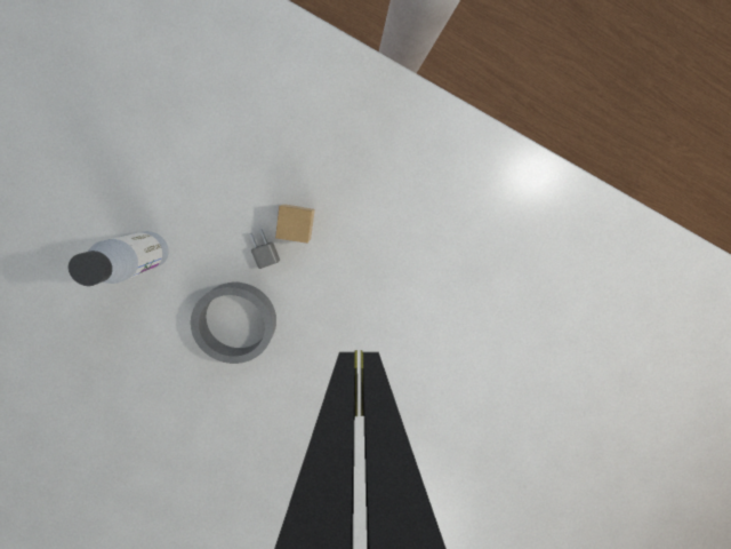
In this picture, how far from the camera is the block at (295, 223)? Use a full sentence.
The camera sees the block at (295, 223) at a depth of 39.8 cm.
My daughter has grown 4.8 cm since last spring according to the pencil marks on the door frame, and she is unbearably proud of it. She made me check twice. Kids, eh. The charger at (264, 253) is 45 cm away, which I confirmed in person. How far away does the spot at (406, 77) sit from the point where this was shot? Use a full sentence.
The depth of the spot at (406, 77) is 42.8 cm.
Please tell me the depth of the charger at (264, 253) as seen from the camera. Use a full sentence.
The range from the camera to the charger at (264, 253) is 45 cm.
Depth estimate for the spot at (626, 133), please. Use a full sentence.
The distance from the camera to the spot at (626, 133) is 113.7 cm.
